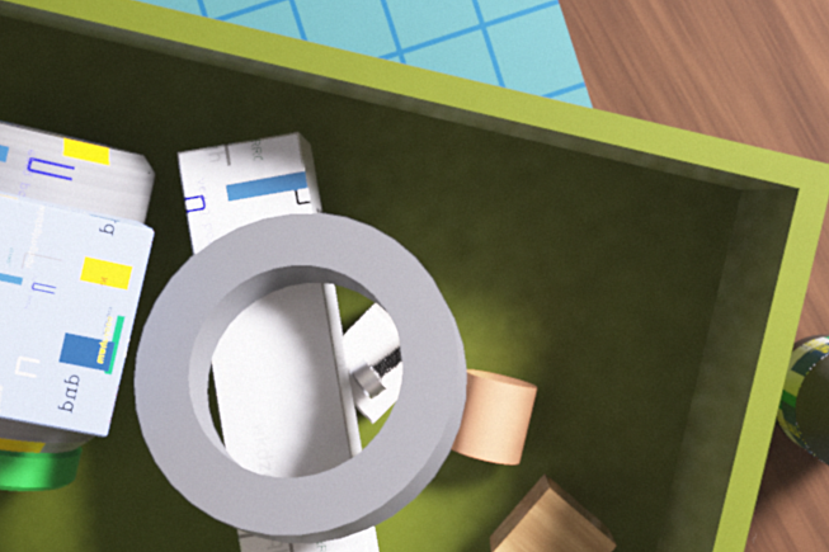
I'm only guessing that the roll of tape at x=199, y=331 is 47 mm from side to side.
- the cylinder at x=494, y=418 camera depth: 674 mm
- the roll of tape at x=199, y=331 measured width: 117 mm
